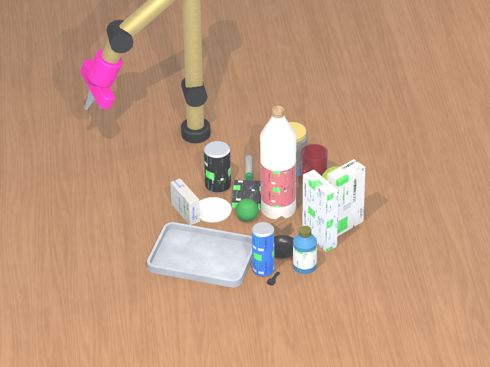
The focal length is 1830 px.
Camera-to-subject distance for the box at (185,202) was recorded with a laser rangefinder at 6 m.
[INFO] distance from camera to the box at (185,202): 6 m.
